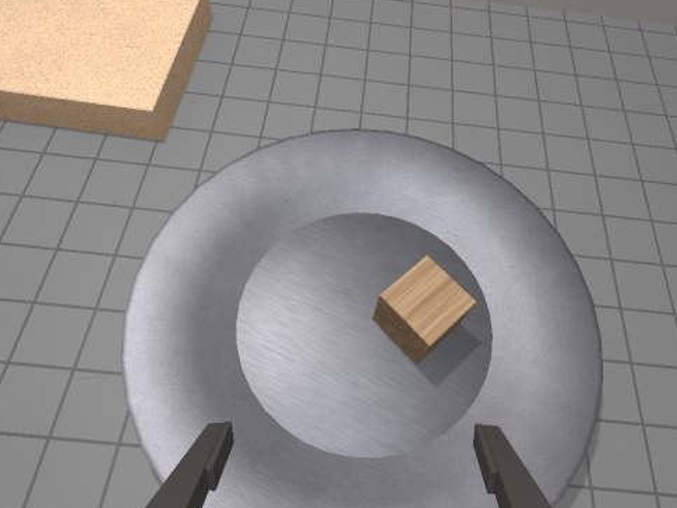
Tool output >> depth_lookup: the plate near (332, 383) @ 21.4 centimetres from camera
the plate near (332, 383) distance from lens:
21.4 centimetres
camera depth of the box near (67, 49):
27.7 centimetres
